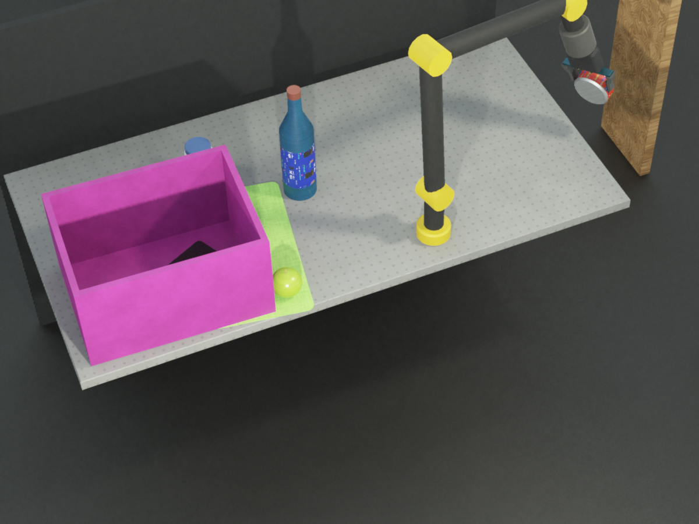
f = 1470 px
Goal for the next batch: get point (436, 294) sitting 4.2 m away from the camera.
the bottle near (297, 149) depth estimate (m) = 3.2
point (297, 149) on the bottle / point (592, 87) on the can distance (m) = 0.67
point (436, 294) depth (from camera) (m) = 3.92
